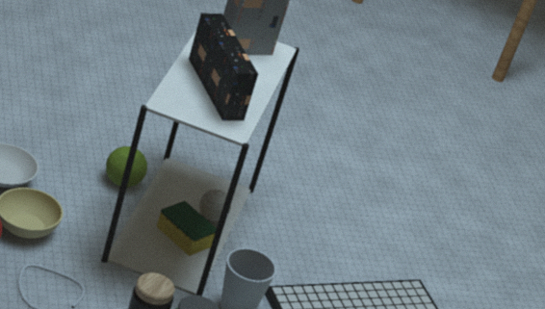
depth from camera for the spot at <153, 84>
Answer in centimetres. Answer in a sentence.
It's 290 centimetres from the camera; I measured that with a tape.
Seen from the camera, the spot at <153, 84> lies at a depth of 290 centimetres.

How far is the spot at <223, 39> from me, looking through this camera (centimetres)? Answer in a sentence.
The z-distance from the camera to the spot at <223, 39> is 230 centimetres.

